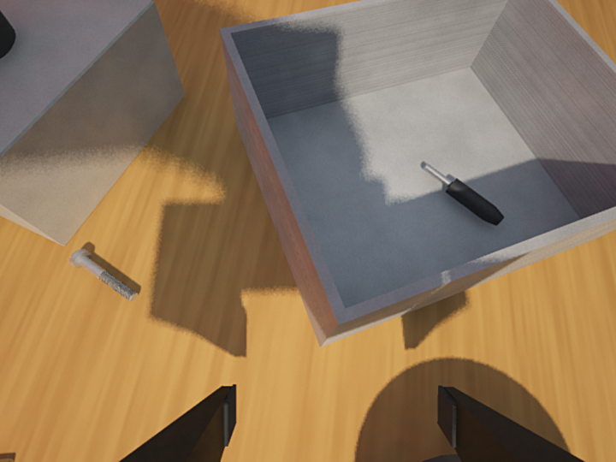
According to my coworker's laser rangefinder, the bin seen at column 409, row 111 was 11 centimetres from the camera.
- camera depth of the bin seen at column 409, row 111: 11 centimetres
